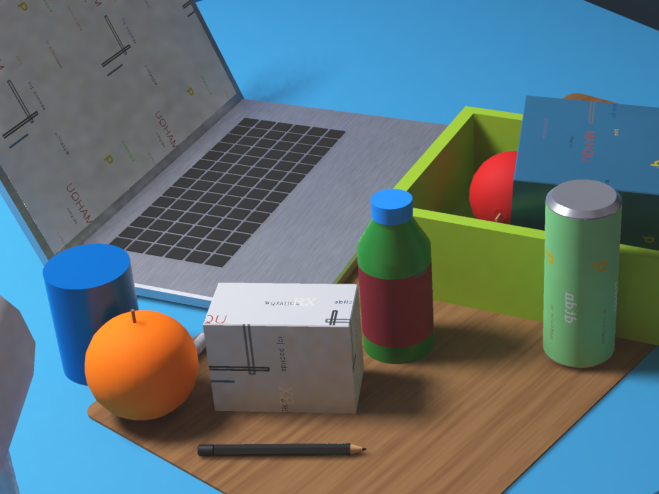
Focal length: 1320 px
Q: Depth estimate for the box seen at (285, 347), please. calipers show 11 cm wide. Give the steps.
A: Real size = 11.0 cm (as stated)
Endpoints: (205, 347), (362, 349)
Size in pixels = sqrt((362 - 205)^2 + (349 - 347)^2) = 157 px
Depth = focal length * real size / size in pixels = 1320 * 11.0 / 157 = 92.5 cm
